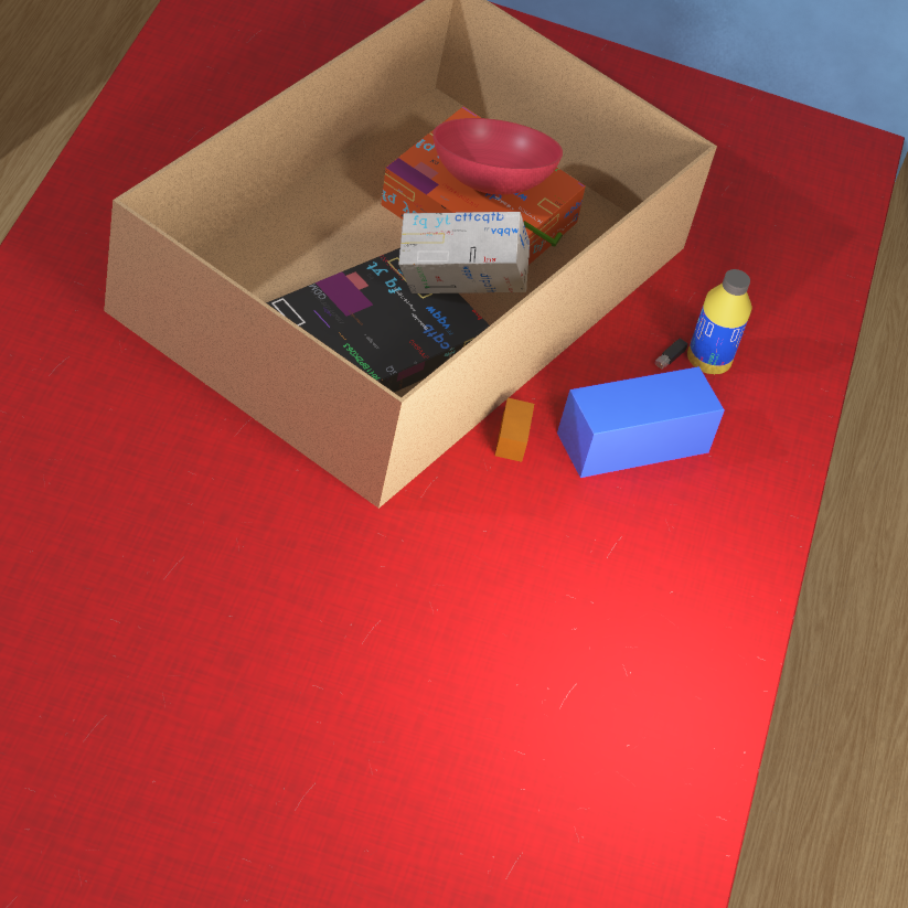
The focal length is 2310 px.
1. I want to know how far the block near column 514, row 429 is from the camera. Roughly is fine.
2.6m
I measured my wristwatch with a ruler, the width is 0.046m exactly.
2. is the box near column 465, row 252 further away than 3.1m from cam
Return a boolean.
false
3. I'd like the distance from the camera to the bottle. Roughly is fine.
2.7m
